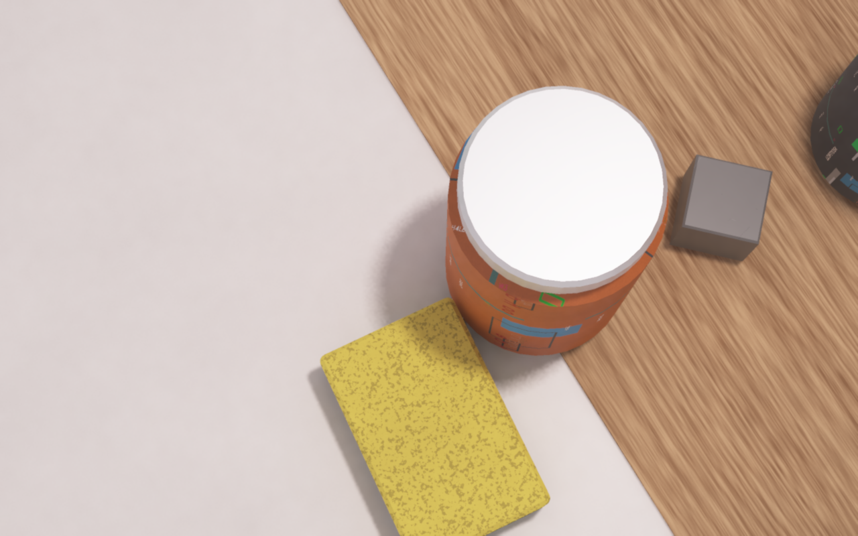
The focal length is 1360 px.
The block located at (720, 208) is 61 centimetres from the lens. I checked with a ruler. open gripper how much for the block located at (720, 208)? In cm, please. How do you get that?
Depth = 61.0 cm (as stated)
Edge pixels: (679, 198), (763, 217)
Size in the image = sqrt((763 - 679)**2 + (217 - 198)**2) = 86 px
True size = depth * size in the image / focal length = 61.0 * 86 / 1360 = 3.9 cm
